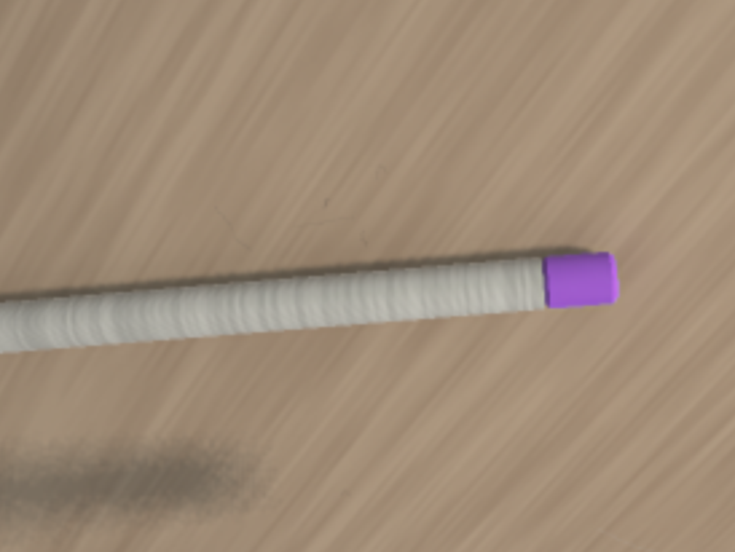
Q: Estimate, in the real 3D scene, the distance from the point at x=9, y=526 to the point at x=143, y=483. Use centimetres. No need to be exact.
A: 3 centimetres.
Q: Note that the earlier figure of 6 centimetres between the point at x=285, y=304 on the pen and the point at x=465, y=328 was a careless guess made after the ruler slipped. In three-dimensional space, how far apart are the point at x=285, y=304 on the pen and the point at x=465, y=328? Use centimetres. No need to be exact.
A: 4 centimetres.
